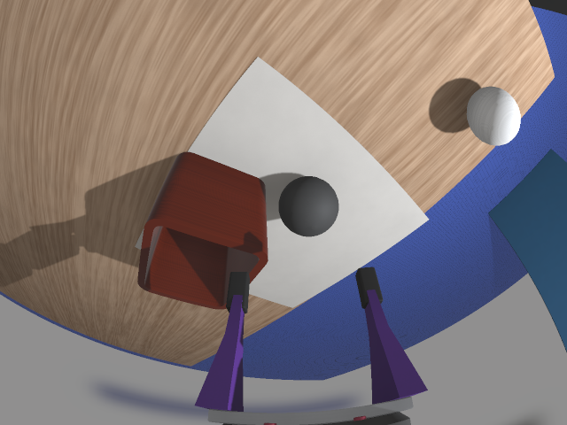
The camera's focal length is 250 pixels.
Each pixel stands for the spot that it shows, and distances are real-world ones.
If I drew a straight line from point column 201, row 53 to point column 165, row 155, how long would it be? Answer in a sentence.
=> Measured point to point, point column 201, row 53 and point column 165, row 155 are 10.2 centimeters apart.
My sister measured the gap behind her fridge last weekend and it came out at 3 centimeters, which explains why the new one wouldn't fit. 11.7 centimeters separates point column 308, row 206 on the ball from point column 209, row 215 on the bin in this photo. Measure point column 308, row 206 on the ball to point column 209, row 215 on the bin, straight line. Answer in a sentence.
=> Measured point to point, point column 308, row 206 on the ball and point column 209, row 215 on the bin are 11.7 centimeters apart.
